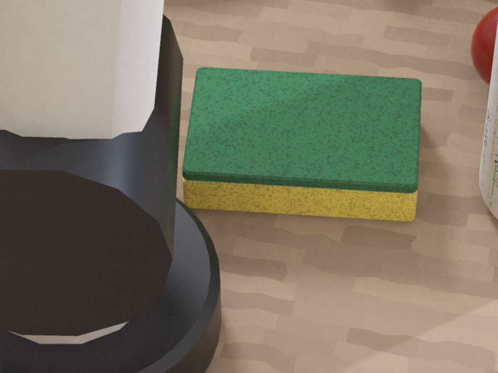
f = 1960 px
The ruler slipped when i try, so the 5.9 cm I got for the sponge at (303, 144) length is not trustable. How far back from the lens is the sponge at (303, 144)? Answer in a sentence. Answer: In camera coordinates, the sponge at (303, 144) has a depth of 86.6 cm.
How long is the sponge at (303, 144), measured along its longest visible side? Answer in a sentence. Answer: The overall length of the sponge at (303, 144) works out to 10.3 cm.
